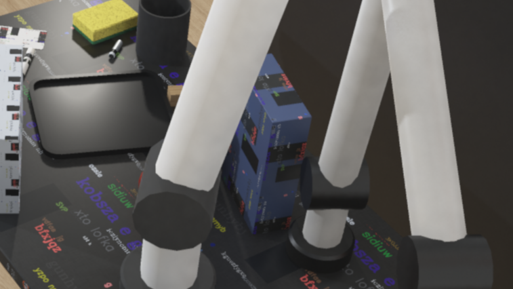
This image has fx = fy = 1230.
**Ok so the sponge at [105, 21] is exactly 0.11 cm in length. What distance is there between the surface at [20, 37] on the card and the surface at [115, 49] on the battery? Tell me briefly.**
Estimated: 0.17 meters.

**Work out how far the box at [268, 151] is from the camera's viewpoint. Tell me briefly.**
1.71 meters, roughly.

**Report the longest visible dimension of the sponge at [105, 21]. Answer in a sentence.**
That 0.11 cm doesn't fit this picture. I'd estimate 0.11 meters.

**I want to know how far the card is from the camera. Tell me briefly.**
Somewhere near 2.13 meters.

